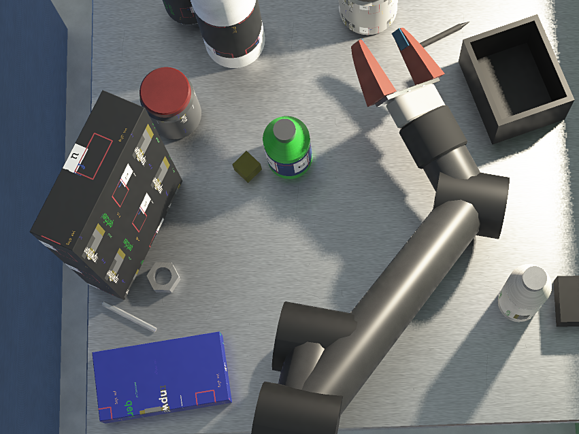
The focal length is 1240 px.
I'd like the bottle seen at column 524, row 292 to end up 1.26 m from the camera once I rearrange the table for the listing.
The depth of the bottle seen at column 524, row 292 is 1.55 m.
